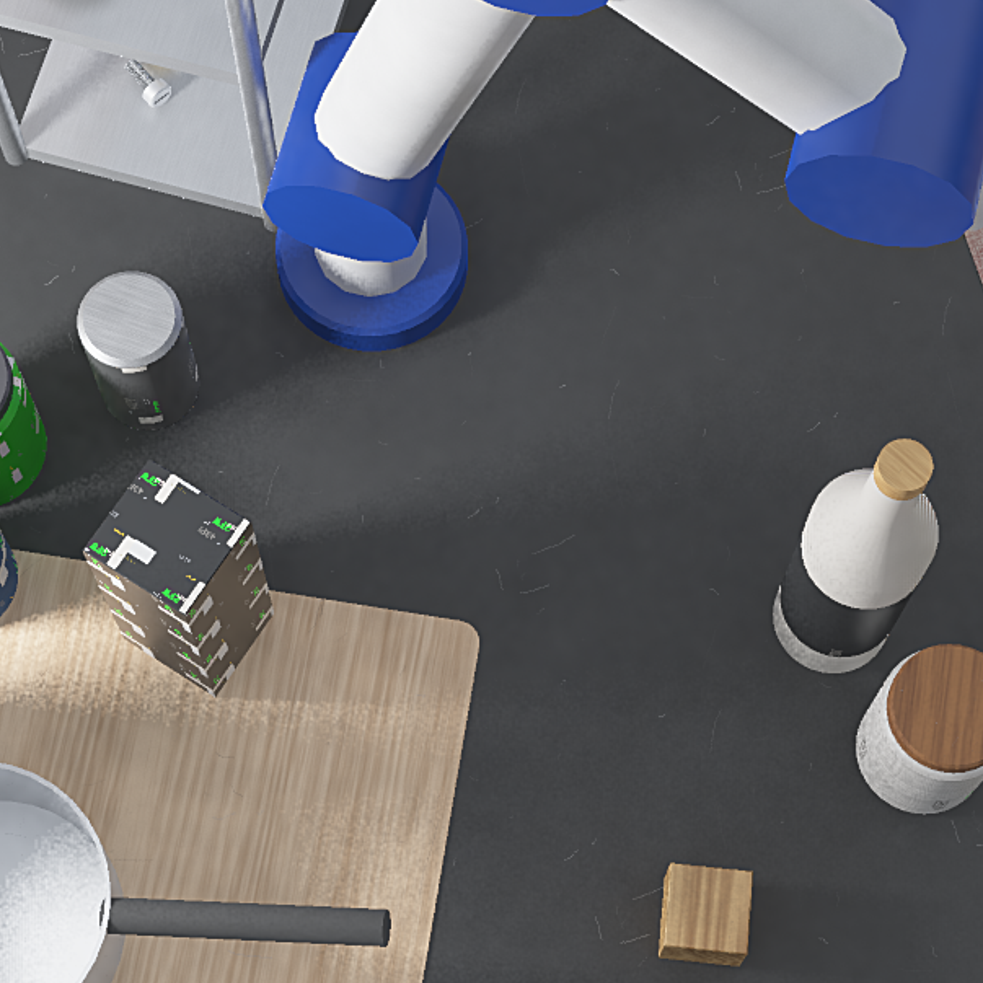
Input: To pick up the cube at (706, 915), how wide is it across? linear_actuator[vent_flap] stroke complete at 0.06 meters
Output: Something like 0.05 meters.
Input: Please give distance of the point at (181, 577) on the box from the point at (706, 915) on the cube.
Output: Close to 0.38 meters.
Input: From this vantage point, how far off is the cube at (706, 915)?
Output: That's 1.57 meters.
